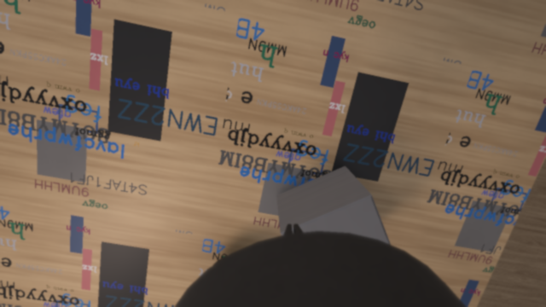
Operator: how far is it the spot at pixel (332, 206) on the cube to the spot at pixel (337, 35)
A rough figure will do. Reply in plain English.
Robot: ~0.11 m
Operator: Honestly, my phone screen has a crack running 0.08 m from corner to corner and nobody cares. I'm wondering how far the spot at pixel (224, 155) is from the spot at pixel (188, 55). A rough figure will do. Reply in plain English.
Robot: It comes to 0.07 m.
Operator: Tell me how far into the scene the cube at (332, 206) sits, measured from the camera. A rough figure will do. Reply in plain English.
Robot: That's 0.16 m.
